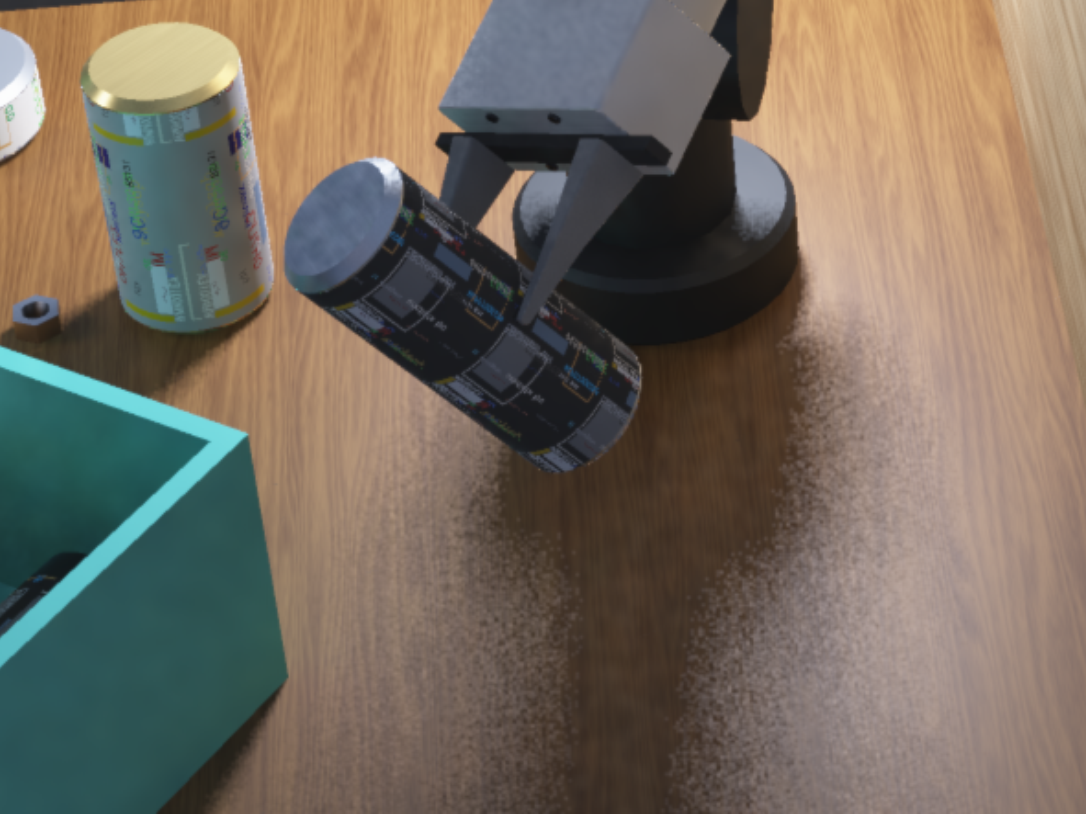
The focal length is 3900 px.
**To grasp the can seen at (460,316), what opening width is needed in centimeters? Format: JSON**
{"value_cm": 5}

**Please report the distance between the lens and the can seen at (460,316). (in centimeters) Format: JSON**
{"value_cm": 132}

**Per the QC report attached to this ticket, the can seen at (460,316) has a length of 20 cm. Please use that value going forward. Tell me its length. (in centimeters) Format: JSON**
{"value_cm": 20}

